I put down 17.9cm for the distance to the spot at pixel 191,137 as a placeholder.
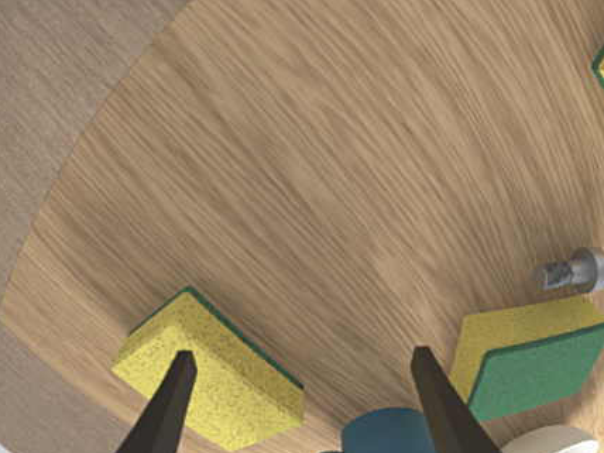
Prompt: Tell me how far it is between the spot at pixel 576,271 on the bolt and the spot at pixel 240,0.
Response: 23.6cm

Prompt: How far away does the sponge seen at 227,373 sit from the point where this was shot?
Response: 17cm

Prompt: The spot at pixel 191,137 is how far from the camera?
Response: 15.6cm

